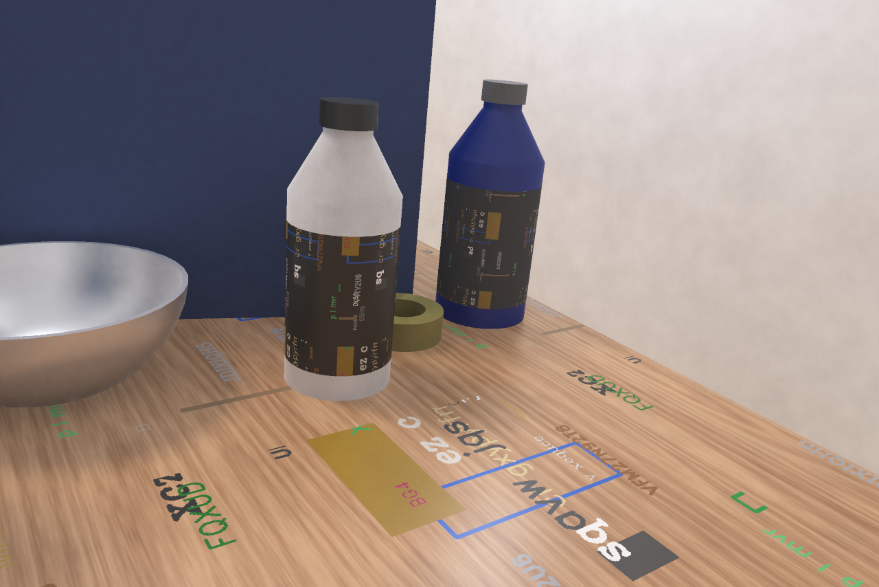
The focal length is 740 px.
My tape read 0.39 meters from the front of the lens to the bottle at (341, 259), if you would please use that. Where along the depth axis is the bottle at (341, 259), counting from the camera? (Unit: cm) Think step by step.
Depth ≈ 39.0 cm (from the question)
No estimate is needed, so the answer is 39.0 cm.
